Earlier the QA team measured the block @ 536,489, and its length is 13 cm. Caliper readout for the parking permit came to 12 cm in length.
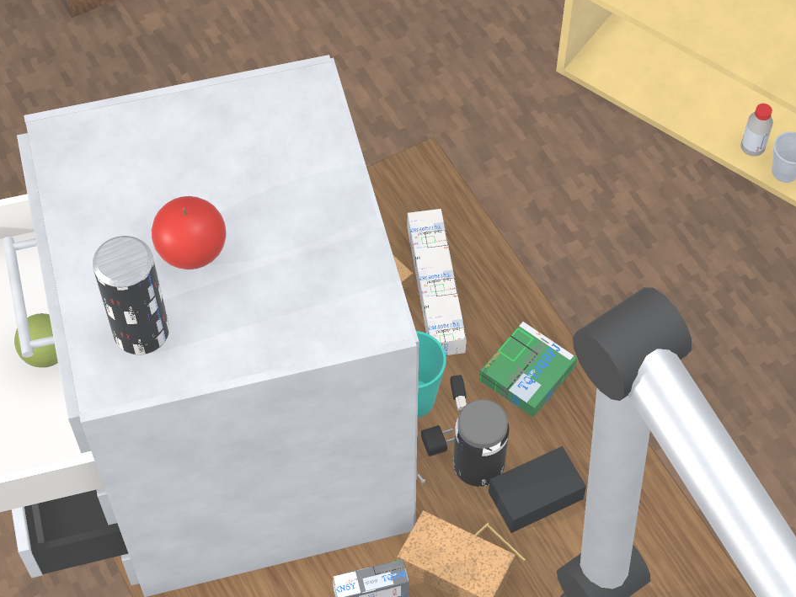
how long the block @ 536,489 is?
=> 13 cm.
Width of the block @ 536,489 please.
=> Approximately 8 cm.
